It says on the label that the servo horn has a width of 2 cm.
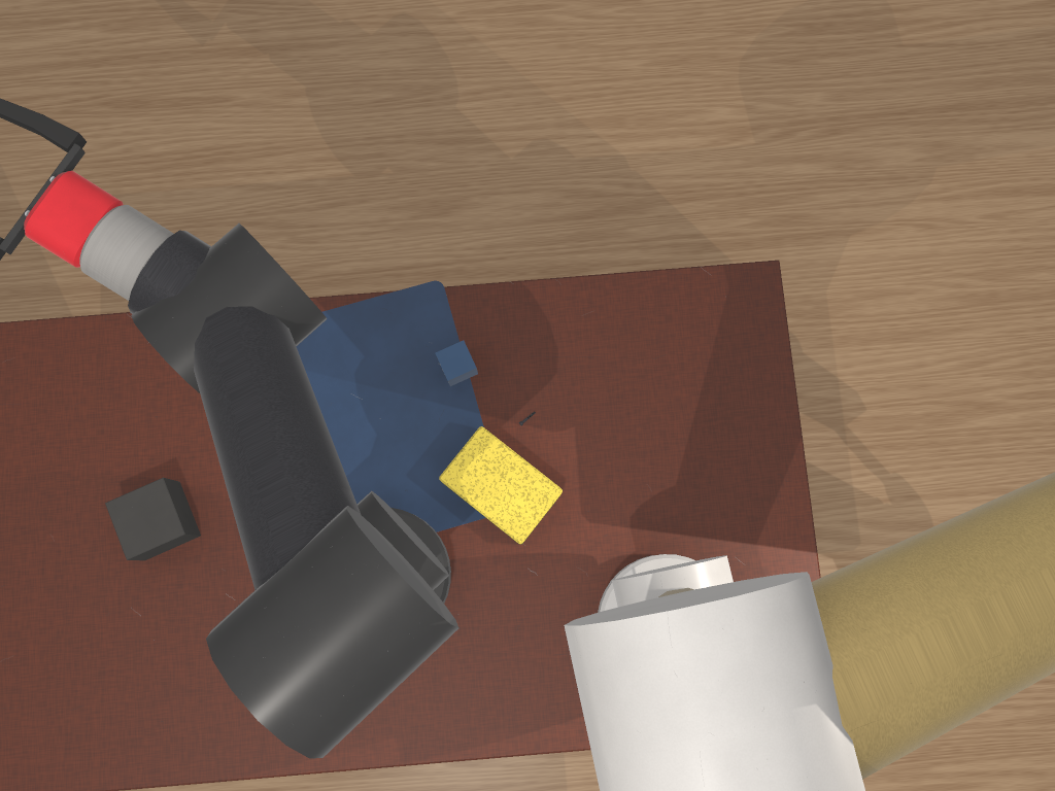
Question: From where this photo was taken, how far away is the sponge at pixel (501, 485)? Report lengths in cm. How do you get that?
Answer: Real size ≈ 7.2 cm
Edges: (479, 512), (522, 458)
Size in pixels = √((522 − 479)² + (512 − 458)²) = 69 px
Focal length ≈ 1000 px
Depth = focal length × real size / size in pixels = 1000 × 7.2 / 69 = 104.3 cm
